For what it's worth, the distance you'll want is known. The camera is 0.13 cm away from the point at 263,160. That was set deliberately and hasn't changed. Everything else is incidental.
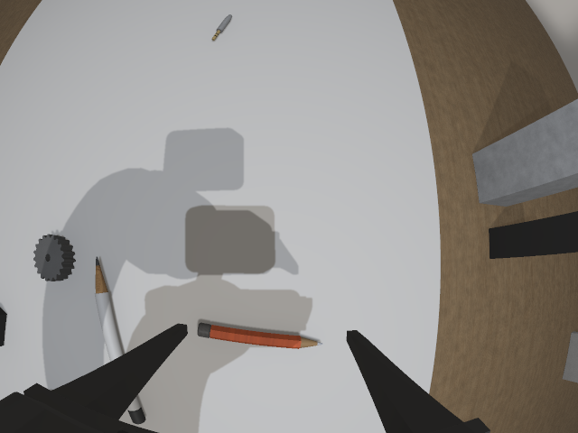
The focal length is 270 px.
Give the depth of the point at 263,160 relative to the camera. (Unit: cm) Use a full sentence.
It looks closer to 20.7 cm, so I'd double-check that 0.13 cm.
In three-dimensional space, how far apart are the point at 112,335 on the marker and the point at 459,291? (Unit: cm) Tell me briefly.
I get 134.6 cm.
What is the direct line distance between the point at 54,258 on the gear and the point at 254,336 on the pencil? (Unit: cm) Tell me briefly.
17 cm or so.
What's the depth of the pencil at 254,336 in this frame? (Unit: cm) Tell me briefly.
17.6 cm from the camera.
